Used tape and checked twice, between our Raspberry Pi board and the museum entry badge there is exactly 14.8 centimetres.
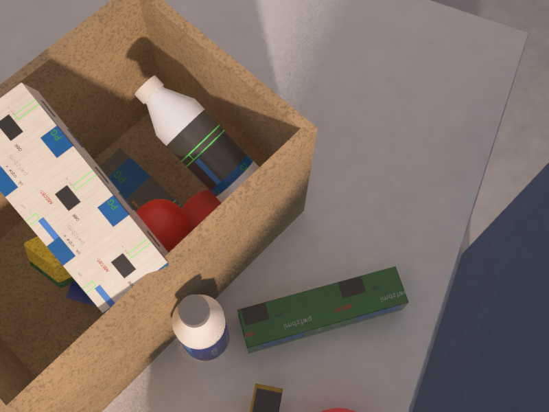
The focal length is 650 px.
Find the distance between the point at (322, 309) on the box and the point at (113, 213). roughly 28.9 centimetres
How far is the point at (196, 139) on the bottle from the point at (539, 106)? Around 156.3 centimetres, point to point.
